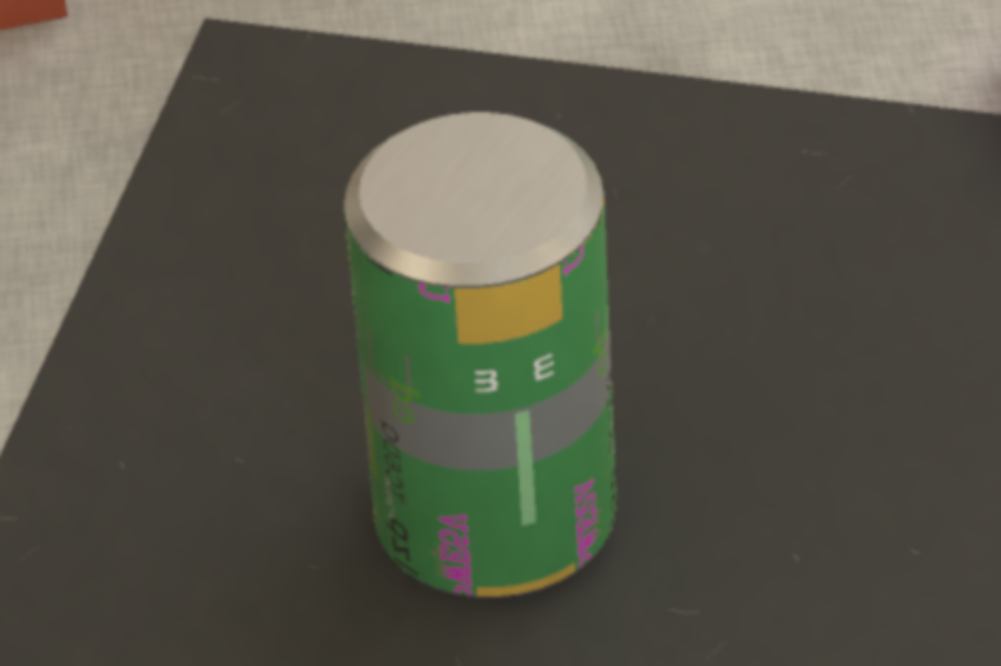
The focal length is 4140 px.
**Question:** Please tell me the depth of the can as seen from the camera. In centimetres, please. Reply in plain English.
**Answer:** That's 104.9 cm.

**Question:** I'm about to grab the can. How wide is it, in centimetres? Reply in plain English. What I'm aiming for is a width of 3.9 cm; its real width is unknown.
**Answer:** 6.5 cm, roughly.

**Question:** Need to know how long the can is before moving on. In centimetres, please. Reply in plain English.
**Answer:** My estimate is 13.2 cm.

